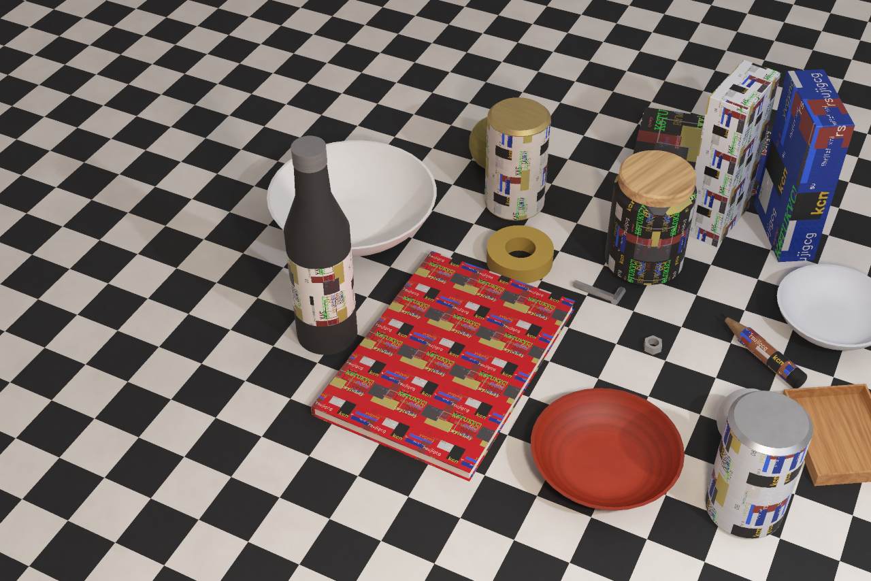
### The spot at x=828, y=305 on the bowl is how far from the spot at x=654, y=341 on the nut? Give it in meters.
0.188 m.

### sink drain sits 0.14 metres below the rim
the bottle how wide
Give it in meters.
0.059 m.

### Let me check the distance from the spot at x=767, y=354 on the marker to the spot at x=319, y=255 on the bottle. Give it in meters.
0.436 m.

